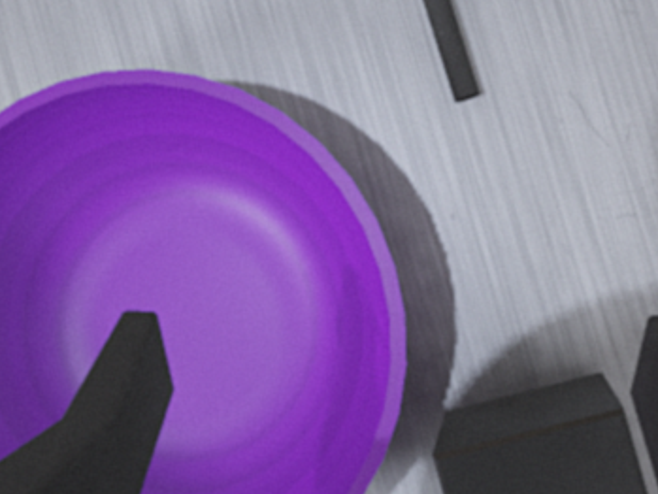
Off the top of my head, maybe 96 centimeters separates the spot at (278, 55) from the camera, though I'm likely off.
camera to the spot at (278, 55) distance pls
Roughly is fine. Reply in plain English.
Estimated at 20 centimeters.
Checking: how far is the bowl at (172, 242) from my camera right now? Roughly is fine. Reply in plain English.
It's 20 centimeters away.
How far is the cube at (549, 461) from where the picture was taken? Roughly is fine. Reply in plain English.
Maybe 15 centimeters.
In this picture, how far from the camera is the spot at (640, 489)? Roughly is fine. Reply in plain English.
I'd estimate 15 centimeters.
